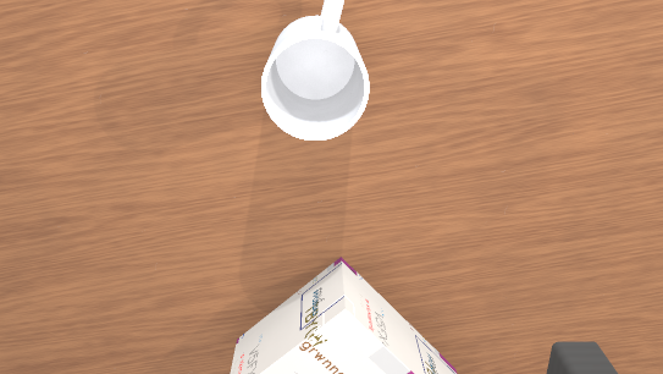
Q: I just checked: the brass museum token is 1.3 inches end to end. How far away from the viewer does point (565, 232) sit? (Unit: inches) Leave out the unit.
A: 20
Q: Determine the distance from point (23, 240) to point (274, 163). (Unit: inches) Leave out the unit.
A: 9
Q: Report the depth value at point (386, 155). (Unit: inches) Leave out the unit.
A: 19
